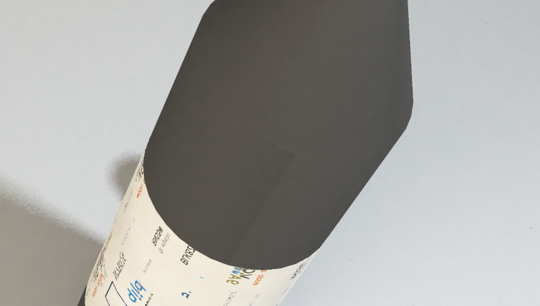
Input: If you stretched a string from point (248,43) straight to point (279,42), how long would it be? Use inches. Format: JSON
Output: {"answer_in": 0.5}
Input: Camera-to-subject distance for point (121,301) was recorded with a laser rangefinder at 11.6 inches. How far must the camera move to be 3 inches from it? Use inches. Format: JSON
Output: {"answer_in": 8.6}
